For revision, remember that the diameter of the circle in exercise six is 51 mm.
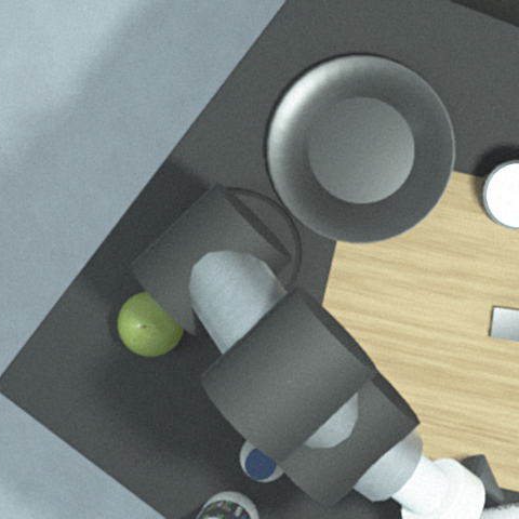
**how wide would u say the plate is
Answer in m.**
The width across the plate works out to 0.19 meters.

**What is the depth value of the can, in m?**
The distance from the camera to the can is 1.3 meters.

